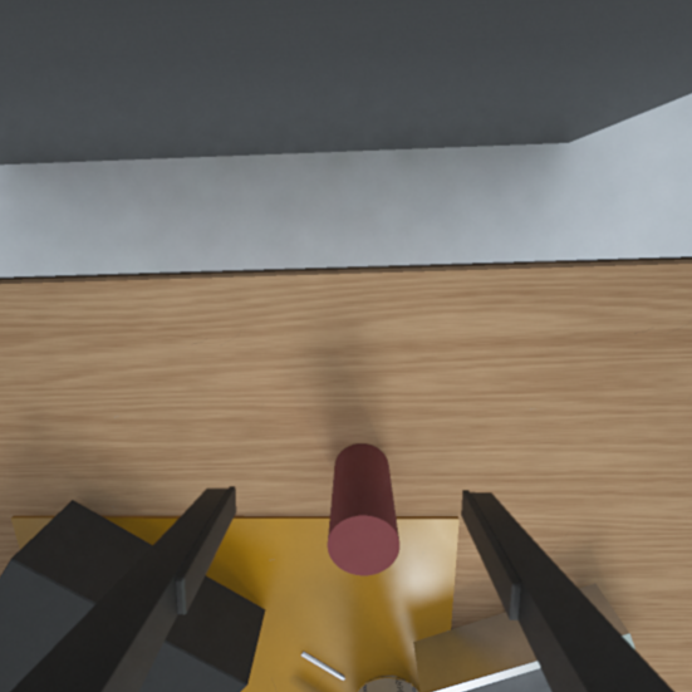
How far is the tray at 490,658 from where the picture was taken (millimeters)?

The camera sees the tray at 490,658 at a depth of 275 mm.

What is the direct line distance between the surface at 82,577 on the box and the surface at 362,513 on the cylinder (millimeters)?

A straight line from the surface at 82,577 on the box to the surface at 362,513 on the cylinder would be 180 mm long.

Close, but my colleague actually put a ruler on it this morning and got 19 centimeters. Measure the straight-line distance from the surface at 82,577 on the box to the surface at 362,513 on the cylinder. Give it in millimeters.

The vector from the surface at 82,577 on the box to the surface at 362,513 on the cylinder has a length of 190 mm.

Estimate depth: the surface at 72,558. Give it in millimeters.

The depth of the surface at 72,558 is 264 mm.

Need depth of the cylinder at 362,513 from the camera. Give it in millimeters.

The depth of the cylinder at 362,513 is 213 mm.

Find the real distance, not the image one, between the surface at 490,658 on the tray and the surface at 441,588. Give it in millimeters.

Going straight from the surface at 490,658 on the tray to the surface at 441,588 covers 53 mm.

